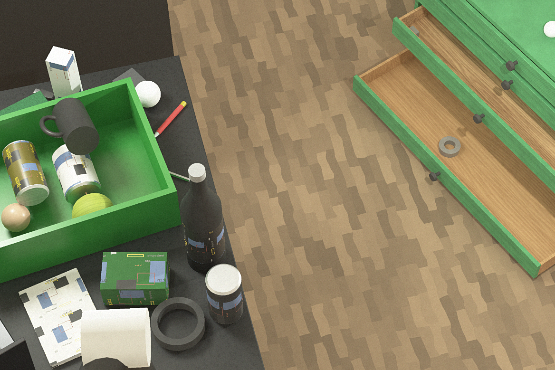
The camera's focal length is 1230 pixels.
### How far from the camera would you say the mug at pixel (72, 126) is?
239 centimeters

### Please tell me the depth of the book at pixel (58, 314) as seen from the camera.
232 centimeters

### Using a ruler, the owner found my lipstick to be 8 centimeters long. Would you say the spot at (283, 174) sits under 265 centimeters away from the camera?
no

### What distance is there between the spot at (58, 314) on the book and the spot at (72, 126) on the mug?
37 centimeters

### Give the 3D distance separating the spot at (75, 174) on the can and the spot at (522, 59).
131 centimeters

